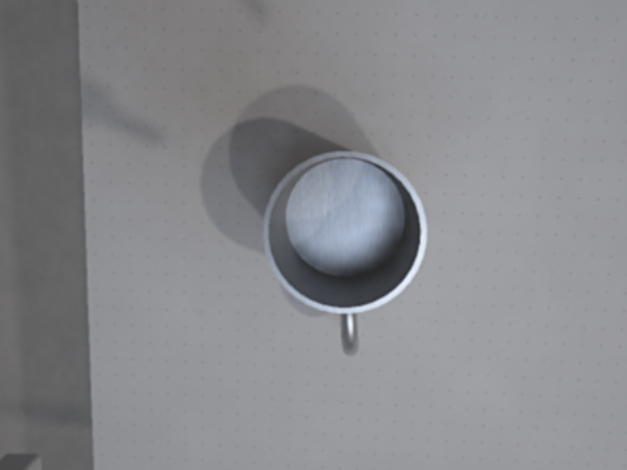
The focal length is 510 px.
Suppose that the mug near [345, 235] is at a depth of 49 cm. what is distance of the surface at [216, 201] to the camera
50 cm.
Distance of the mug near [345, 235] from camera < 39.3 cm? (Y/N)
N.
